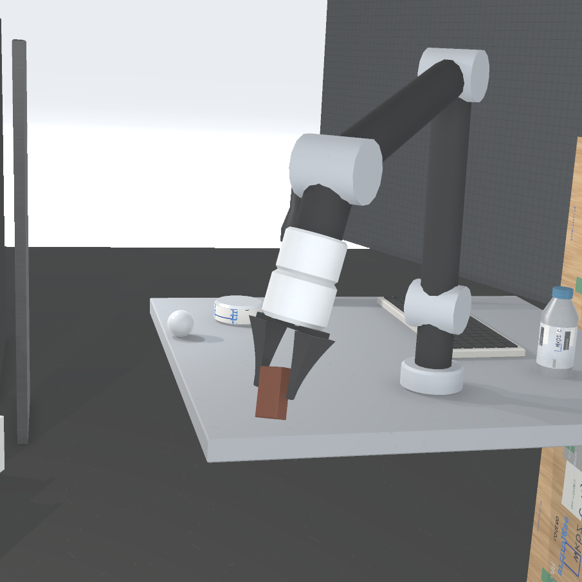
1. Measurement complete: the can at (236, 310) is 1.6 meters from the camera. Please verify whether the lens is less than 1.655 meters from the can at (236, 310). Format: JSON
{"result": true}
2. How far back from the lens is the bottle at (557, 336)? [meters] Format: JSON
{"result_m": 1.408}
